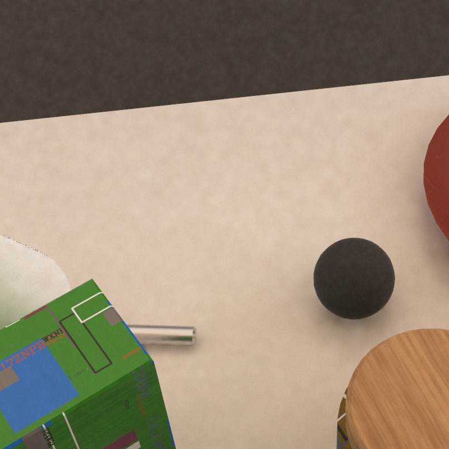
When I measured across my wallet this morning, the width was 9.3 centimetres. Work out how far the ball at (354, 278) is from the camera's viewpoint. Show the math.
Physical span ~ 4.2 cm
Endpoints: (325, 249), (382, 307)
Span in pixels = sqrt((382 - 325)**2 + (307 - 249)**2) = 81 px
Focal length ~ 1020 px
Distance = focal length * physical span / span in pixels = 1020 * 4.2 / 81 = 52.9 cm
